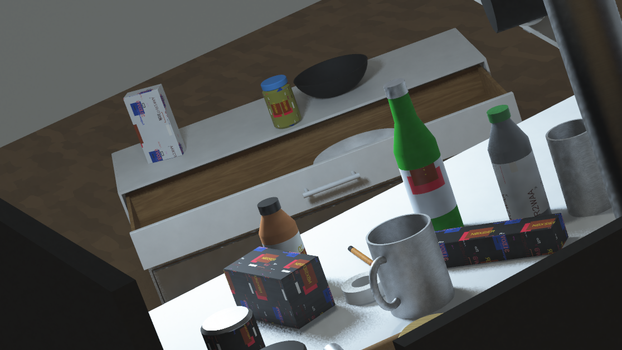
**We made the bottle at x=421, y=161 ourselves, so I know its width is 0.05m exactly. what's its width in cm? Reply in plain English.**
I'll go with the given 5 centimeters.

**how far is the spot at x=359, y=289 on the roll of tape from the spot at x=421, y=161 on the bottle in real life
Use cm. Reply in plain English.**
It comes to 17 centimeters.

